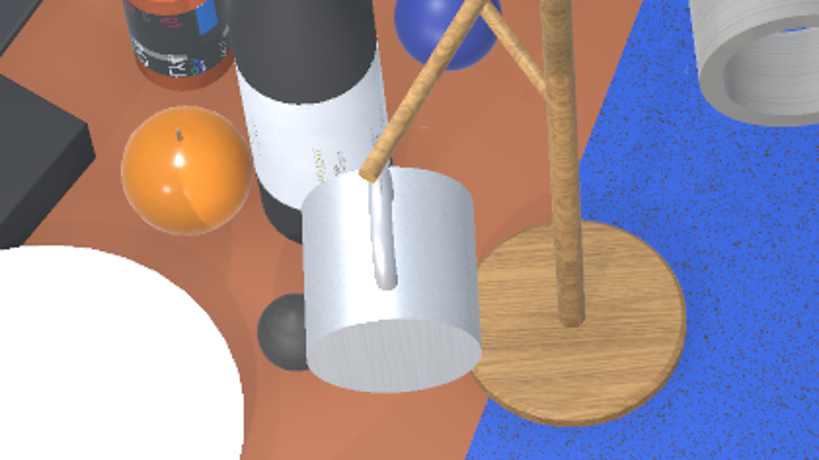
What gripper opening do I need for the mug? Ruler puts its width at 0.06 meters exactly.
0.06 meters
